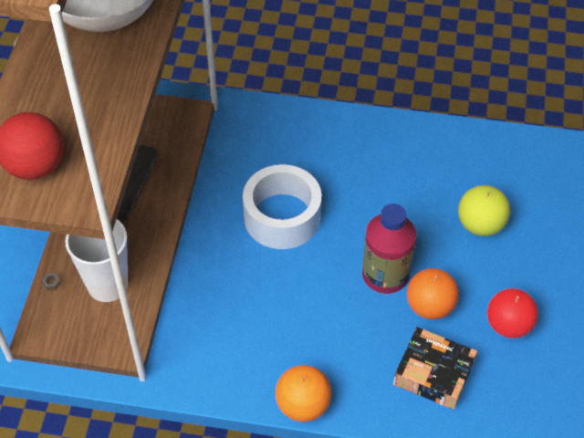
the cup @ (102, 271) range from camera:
128.5 cm
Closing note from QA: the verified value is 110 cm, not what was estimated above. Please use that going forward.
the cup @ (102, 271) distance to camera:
110 cm
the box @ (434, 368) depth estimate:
110.1 cm
